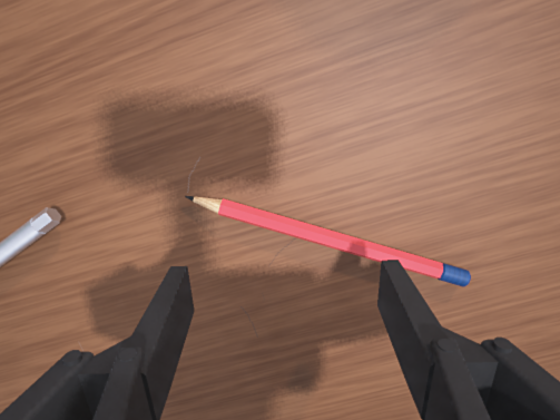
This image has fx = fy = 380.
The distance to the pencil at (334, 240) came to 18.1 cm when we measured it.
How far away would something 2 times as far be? 36.2 cm.
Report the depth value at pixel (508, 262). 18.7 cm.
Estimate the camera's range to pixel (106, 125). 18.2 cm.
